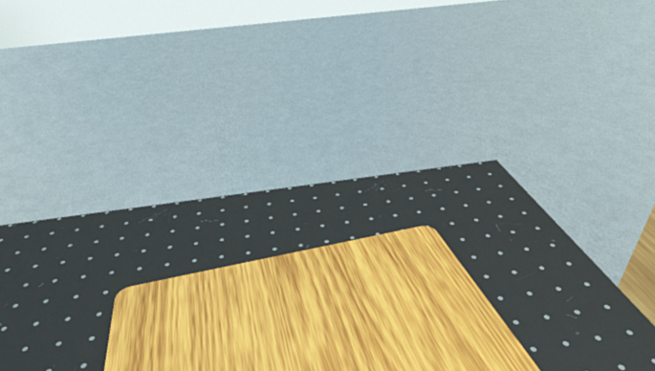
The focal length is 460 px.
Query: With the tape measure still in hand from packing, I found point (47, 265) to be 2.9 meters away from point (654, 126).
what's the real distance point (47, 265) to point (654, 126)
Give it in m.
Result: Based on your figure, 2.9 meters.
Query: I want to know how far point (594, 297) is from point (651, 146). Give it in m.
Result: 2.406 meters
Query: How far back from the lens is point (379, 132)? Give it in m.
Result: 2.592 meters.
